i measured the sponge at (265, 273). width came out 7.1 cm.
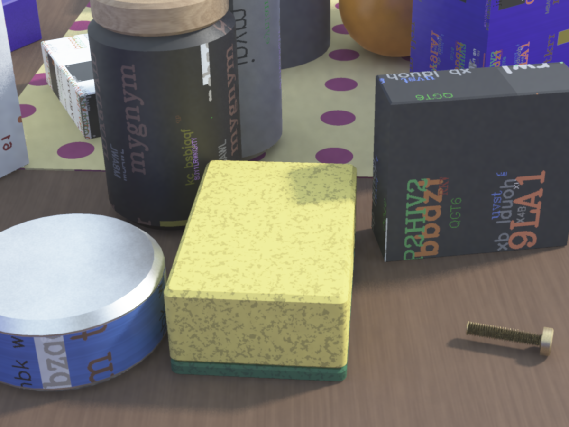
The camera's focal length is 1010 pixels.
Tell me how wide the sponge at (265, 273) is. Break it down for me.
Physical size = 7.1 cm, as given
Answer: 7.1 cm
